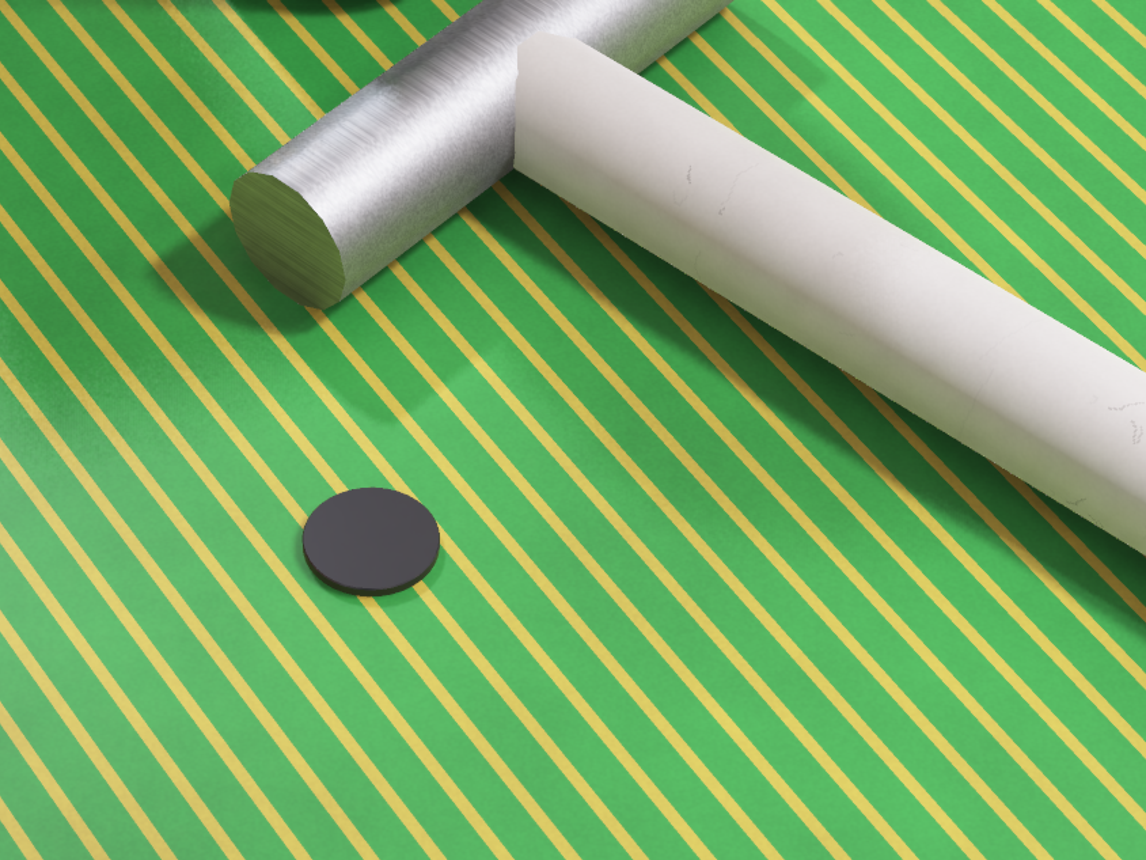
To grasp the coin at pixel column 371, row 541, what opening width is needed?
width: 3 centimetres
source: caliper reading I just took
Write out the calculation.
True span ≈ 3.0 cm (given)
So the width is 3.0 cm.
